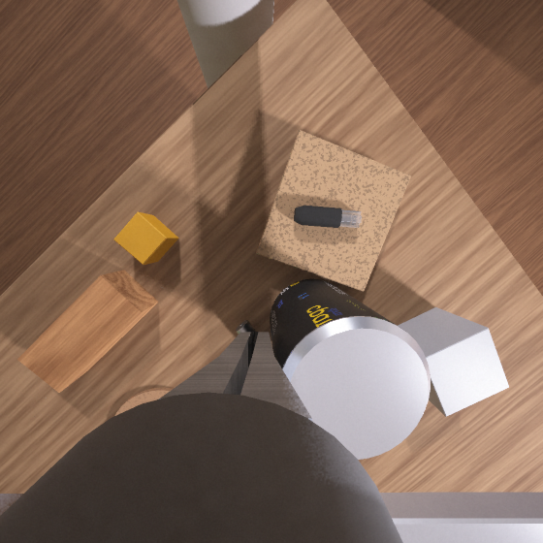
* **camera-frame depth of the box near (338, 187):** 18 cm.
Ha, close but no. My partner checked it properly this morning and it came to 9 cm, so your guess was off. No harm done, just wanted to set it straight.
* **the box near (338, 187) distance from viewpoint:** 9 cm.
